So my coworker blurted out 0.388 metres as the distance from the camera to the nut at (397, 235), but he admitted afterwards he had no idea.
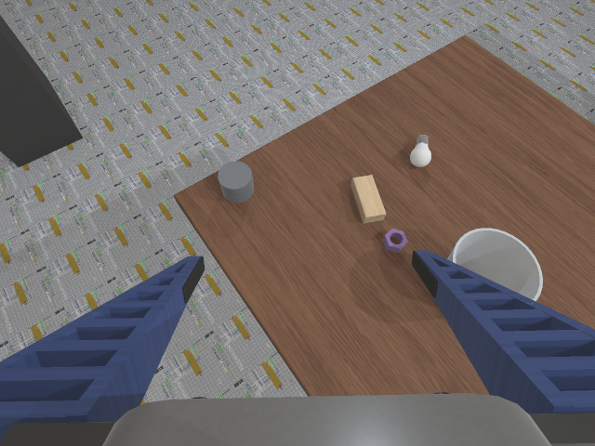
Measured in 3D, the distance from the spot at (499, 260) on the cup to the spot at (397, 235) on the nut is 0.118 metres.
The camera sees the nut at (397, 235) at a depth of 0.45 metres.
